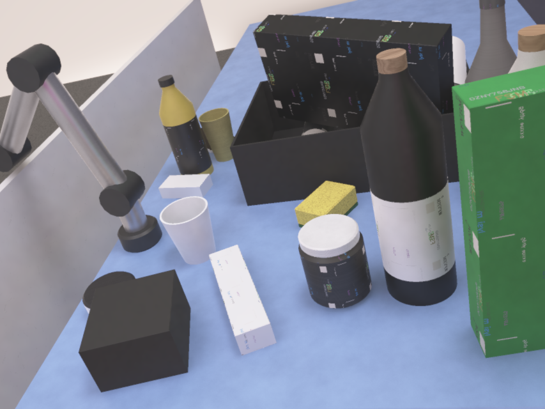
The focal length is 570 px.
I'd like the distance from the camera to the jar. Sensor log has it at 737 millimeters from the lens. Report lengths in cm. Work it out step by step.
Distance = 73.7 cm (as stated)
There's nothing to calculate: the depth is 73.7 cm.
